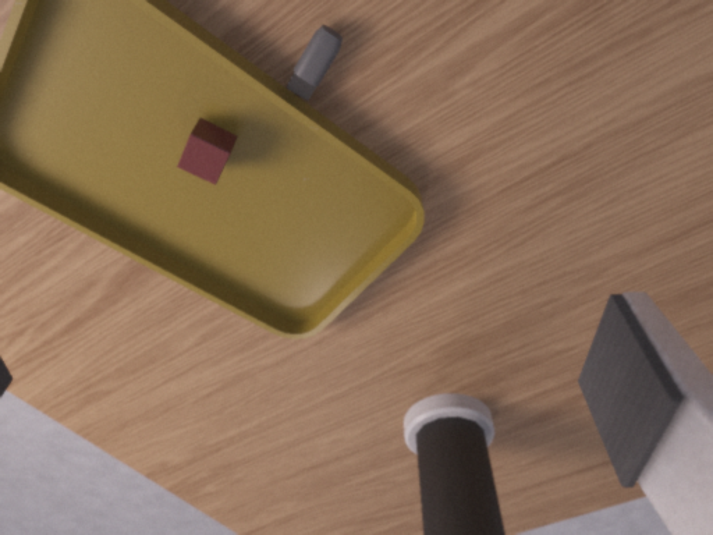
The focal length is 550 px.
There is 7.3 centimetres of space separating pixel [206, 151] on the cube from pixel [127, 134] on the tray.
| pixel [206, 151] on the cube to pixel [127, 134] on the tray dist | 7.3 centimetres |
